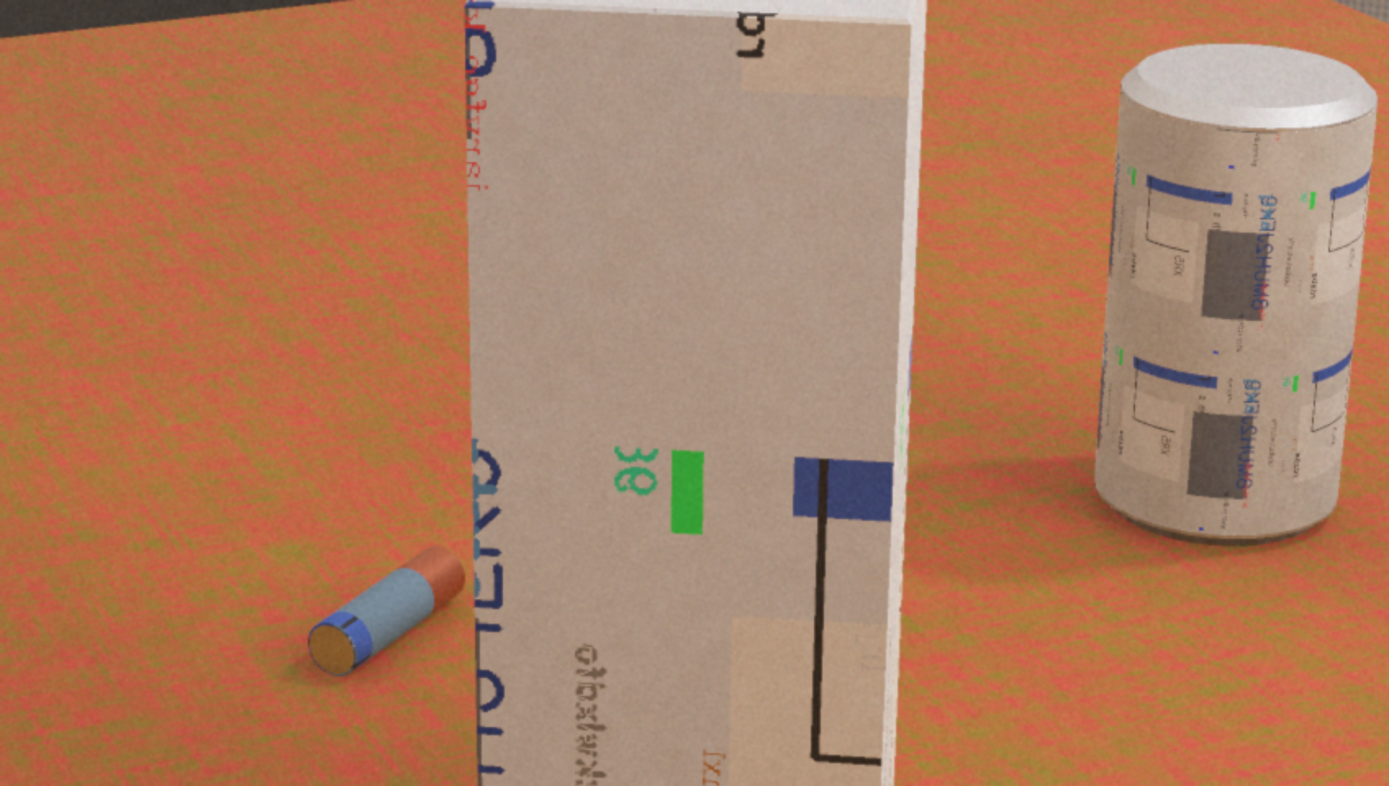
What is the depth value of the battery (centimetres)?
76 centimetres, roughly.
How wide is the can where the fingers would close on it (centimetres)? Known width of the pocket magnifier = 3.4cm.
Looks like 6.5 centimetres.
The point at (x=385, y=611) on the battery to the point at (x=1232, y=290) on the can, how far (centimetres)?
~23.1 centimetres
